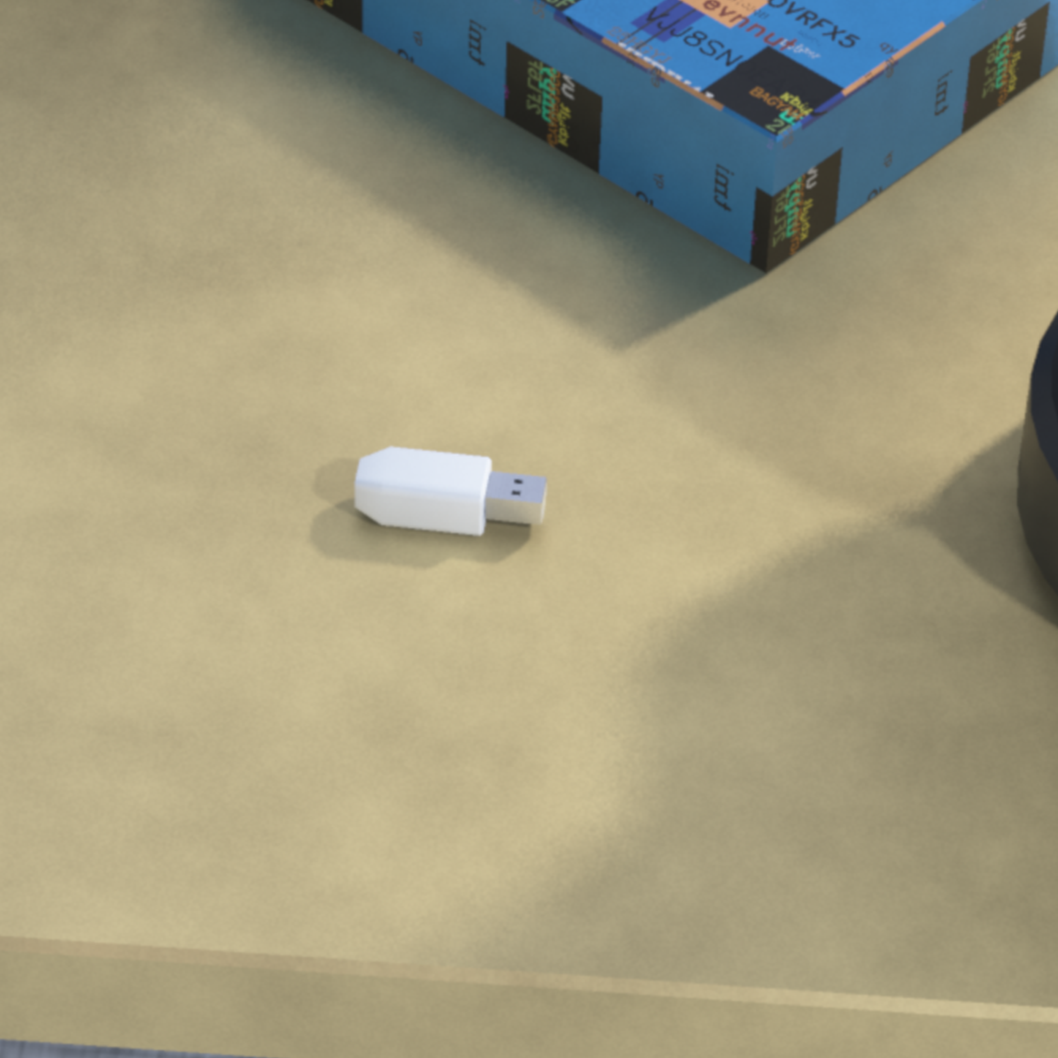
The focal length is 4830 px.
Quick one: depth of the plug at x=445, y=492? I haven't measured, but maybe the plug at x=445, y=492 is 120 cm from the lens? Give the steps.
Actual size ~ 3.9 cm
Opposite edges: (356, 482), (545, 503)
Size in pixels = sqrt((545 - 356)**2 + (503 - 482)**2) = 190 px
Distance from the camera = focal length * actual size / size in pixels = 4830 * 3.9 / 190 = 99.1 cm
